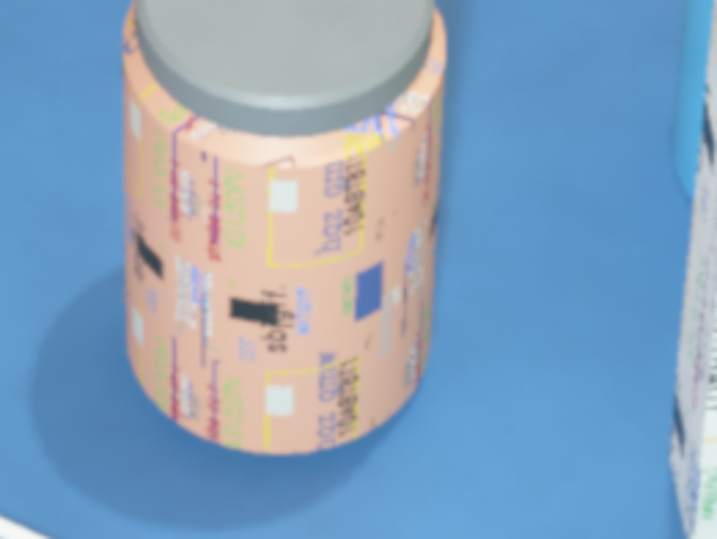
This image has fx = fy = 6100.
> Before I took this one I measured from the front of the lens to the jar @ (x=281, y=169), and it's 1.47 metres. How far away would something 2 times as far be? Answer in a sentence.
It works out to 2.94 metres.
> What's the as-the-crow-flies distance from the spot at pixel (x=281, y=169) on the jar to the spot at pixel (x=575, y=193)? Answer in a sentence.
I get 0.17 metres.
